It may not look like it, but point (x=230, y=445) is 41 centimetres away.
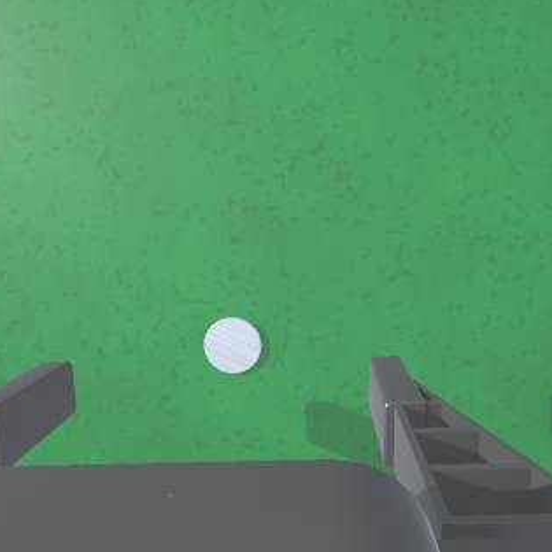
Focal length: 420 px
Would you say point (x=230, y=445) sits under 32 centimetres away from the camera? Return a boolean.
False

